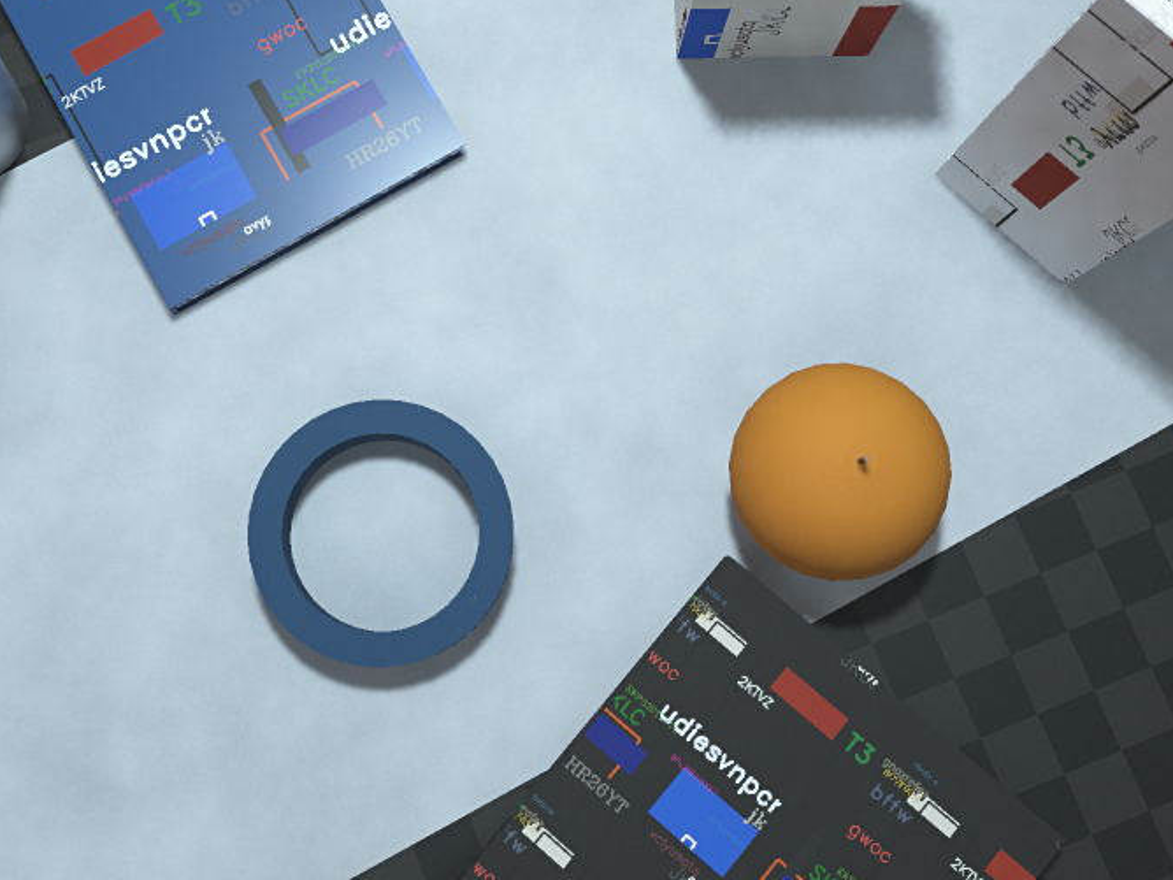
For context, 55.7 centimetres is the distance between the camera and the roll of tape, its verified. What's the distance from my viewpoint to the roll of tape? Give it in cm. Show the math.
Depth = 55.7 cm (given)
Answer: 55.7 cm
